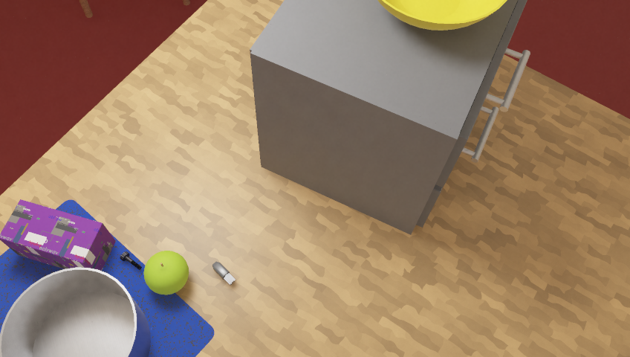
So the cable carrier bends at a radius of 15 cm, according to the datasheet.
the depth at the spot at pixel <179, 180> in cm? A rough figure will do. 95 cm
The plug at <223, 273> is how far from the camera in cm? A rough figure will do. 86 cm
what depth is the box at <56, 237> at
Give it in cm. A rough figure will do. 82 cm
